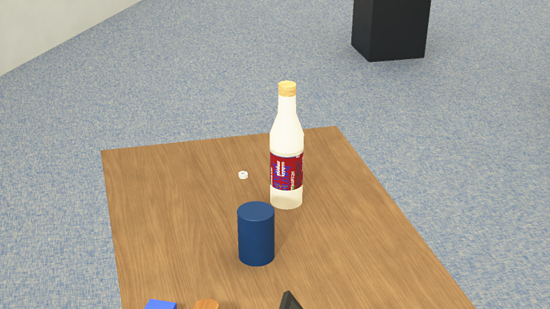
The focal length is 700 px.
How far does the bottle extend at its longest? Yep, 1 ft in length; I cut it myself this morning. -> According to the information above, 1 ft.
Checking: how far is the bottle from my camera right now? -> 5.2 ft.
